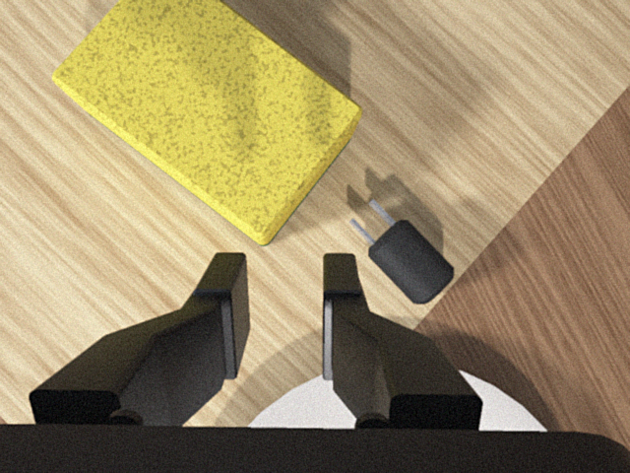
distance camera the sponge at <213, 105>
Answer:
~18.4 centimeters
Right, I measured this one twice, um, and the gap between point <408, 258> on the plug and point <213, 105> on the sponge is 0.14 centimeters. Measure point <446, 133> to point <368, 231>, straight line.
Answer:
~6.3 centimeters
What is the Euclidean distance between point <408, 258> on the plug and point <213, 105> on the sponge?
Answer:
About 10.3 centimeters, going by the photo. Is 0.14 centimeters a typo?
